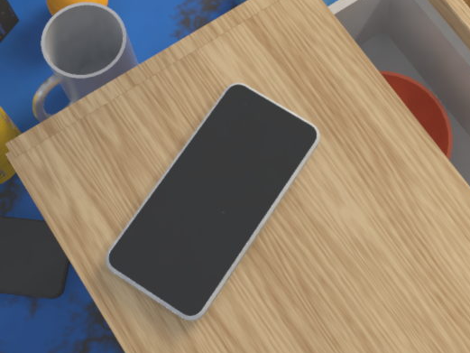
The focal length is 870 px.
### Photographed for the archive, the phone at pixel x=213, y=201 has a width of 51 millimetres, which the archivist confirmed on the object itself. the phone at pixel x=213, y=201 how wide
51 millimetres wide.

